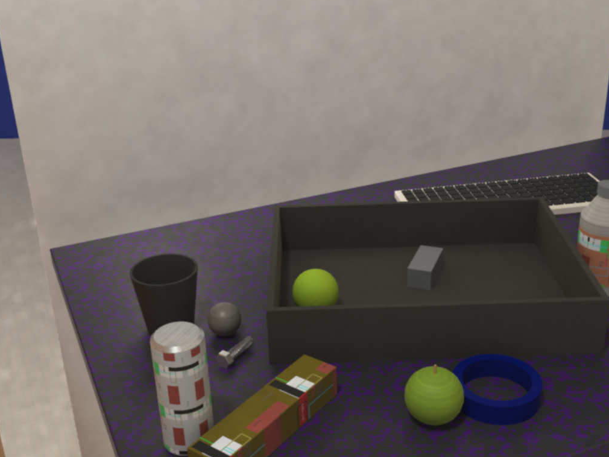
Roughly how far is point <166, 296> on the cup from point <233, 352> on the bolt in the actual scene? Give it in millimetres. 107
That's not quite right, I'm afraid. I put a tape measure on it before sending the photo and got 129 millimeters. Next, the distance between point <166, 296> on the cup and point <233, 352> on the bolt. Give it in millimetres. 129
